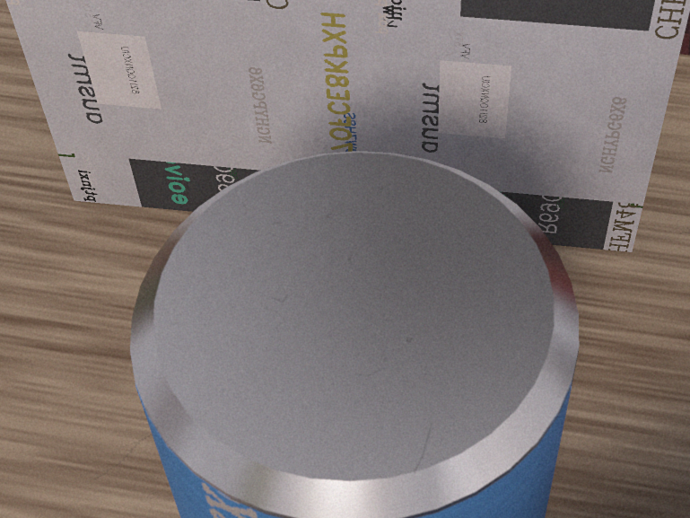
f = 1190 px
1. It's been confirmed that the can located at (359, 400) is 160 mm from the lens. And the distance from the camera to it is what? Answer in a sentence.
The stated value is 160 mm.
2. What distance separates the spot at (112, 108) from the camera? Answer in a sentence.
It's 311 mm away.
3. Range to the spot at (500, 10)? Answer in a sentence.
That's 265 mm.
